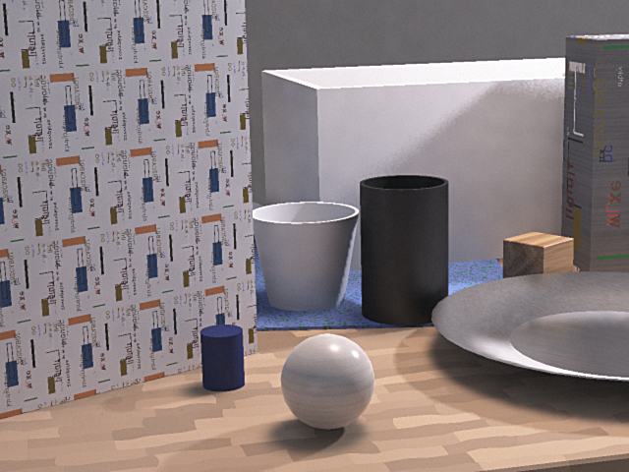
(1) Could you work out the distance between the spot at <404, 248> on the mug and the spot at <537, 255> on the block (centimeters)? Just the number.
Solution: 14.4
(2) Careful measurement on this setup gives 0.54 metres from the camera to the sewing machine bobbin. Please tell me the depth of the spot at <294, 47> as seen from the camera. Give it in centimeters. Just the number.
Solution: 438.7
